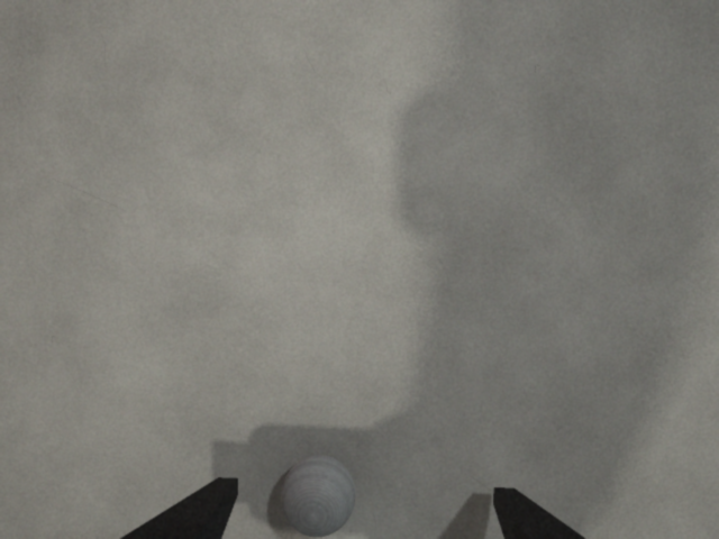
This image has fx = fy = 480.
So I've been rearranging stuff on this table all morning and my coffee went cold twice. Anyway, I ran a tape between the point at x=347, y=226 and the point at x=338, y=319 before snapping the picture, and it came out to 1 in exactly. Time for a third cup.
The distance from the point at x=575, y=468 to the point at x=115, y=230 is 5.6 in.
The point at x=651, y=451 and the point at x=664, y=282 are 1.8 in apart.
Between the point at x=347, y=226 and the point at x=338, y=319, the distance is 1 in.
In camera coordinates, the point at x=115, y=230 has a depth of 5.2 in.
